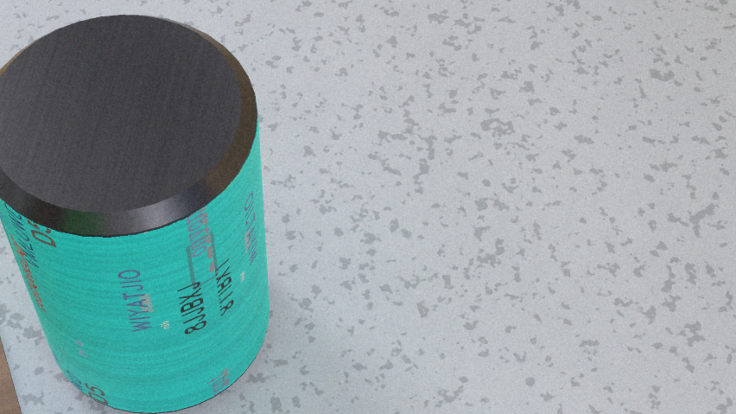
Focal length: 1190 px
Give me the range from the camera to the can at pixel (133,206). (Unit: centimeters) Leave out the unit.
29
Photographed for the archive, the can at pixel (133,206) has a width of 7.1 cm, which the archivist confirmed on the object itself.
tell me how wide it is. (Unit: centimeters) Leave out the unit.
7.1
